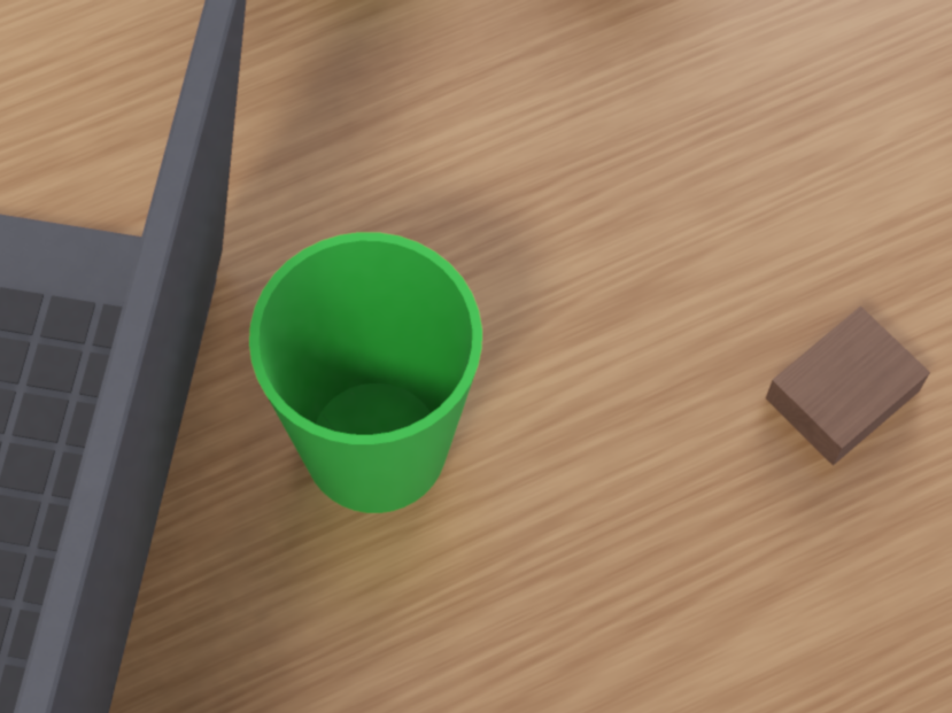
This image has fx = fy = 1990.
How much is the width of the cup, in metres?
It measures about 0.07 m.
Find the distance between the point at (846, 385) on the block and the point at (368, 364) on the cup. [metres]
That's roughly 0.165 m.
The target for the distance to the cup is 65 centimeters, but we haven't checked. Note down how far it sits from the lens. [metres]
It's 0.69 m away.
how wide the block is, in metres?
About 0.046 m across.
